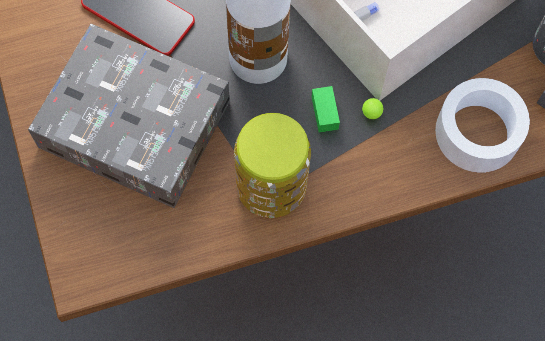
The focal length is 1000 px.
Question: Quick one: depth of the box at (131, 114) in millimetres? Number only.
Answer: 1211

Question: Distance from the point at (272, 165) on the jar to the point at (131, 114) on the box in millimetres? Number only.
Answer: 208

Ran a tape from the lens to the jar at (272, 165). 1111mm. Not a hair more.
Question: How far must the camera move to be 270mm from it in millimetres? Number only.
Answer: 841

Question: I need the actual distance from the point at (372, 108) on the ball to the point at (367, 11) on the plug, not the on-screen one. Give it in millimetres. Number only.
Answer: 144

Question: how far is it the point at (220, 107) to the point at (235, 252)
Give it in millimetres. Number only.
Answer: 182

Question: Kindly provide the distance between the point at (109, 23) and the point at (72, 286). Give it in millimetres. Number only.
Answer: 356

